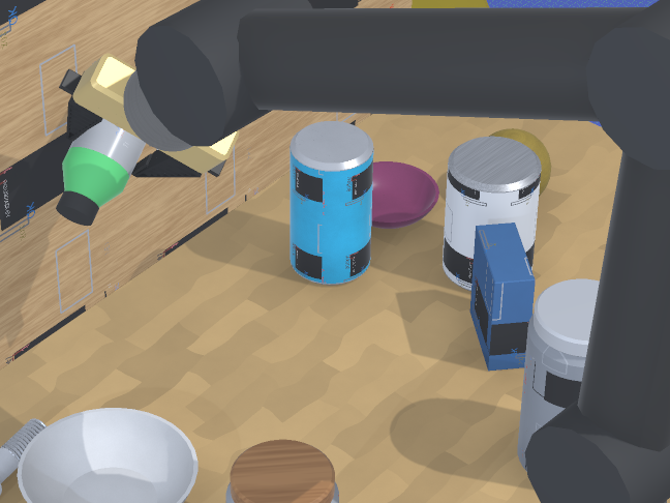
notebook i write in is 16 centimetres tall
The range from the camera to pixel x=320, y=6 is 193.9 centimetres.
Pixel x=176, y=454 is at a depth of 158.4 centimetres.
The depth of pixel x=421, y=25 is 130.1 centimetres.
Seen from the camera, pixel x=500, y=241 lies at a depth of 168 centimetres.
